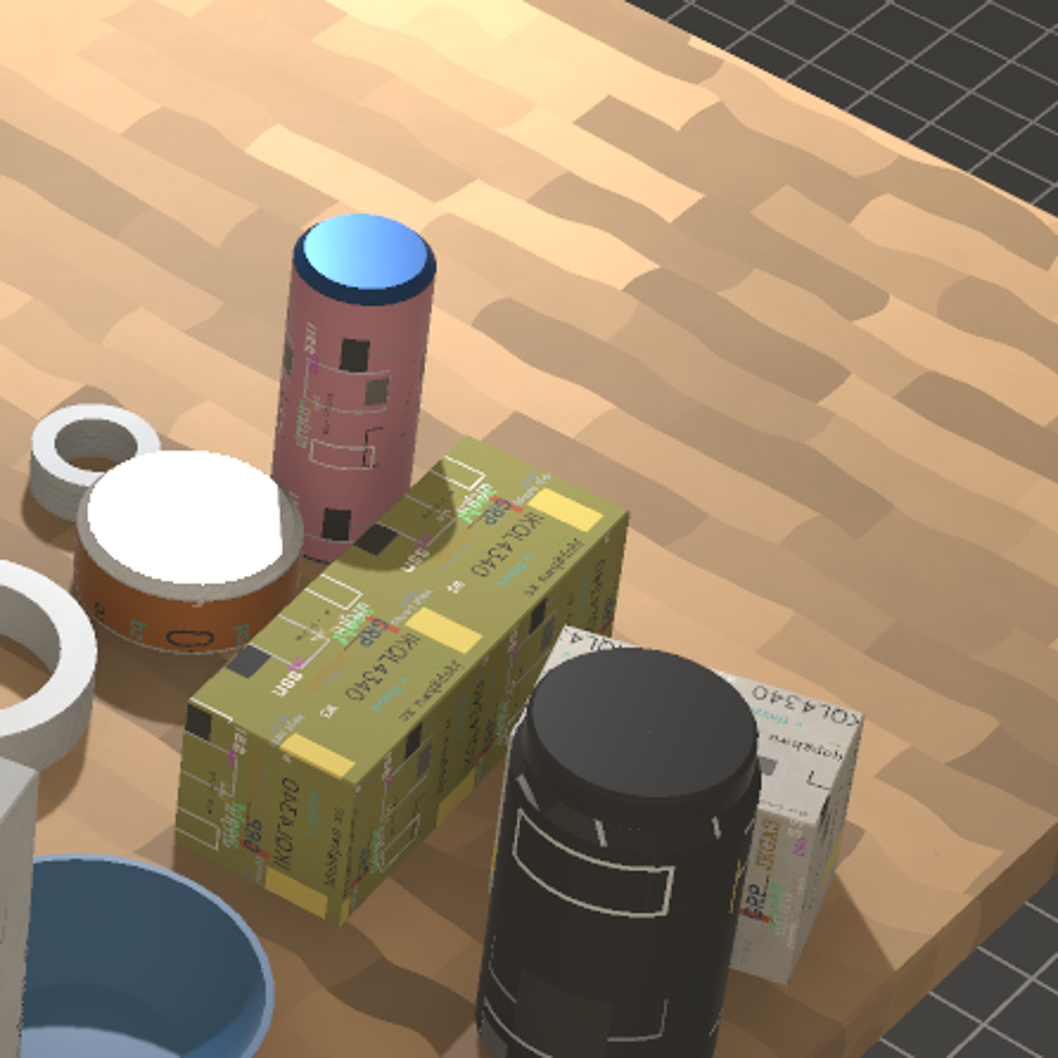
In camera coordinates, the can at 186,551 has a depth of 2.13 metres.
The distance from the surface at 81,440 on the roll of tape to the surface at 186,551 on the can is 0.1 metres.
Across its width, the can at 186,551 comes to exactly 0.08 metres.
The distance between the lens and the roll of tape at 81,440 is 2.13 metres.
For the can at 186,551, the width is 0.08 metres.
